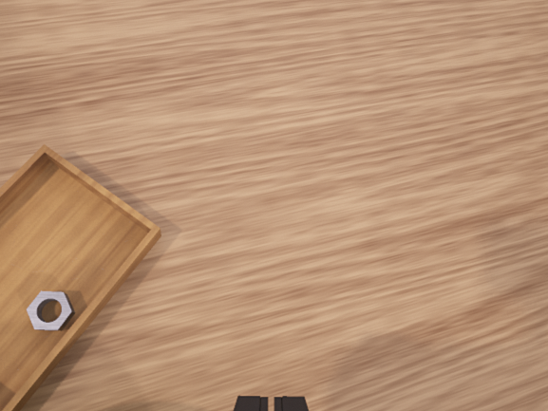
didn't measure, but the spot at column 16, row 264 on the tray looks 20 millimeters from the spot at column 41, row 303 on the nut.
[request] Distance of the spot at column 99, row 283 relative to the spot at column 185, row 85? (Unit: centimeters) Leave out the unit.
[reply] 13.7
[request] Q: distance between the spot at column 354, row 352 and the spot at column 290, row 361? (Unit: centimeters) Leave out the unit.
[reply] 3.9
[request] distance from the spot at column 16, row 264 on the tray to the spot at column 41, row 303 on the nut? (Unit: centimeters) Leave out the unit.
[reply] 2.9
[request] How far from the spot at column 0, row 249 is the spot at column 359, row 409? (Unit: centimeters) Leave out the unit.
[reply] 21.9
